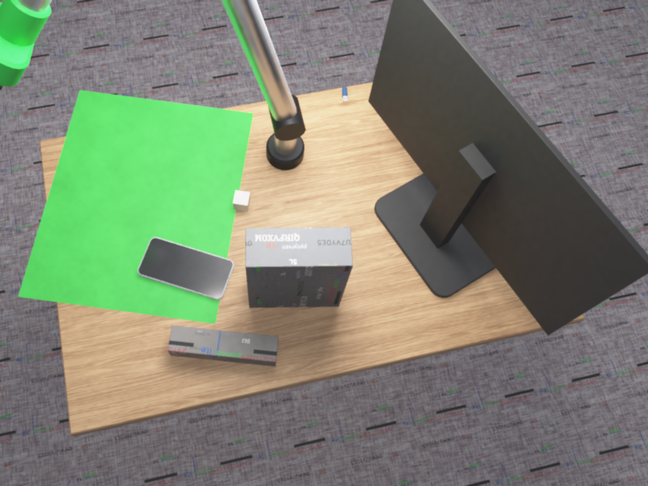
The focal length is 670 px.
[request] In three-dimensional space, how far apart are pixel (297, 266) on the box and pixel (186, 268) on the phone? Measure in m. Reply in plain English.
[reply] A string stretched from pixel (297, 266) on the box to pixel (186, 268) on the phone would measure 0.281 m.
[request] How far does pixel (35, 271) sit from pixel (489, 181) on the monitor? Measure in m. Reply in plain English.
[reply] The vector from pixel (489, 181) on the monitor to pixel (35, 271) has a length of 0.773 m.
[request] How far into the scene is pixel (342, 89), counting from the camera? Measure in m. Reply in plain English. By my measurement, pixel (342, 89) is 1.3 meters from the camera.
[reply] The z-distance from the camera to pixel (342, 89) is 1.3 m.
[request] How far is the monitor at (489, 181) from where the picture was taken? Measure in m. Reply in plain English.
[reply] The camera depth at the monitor at (489, 181) is 0.977 m.
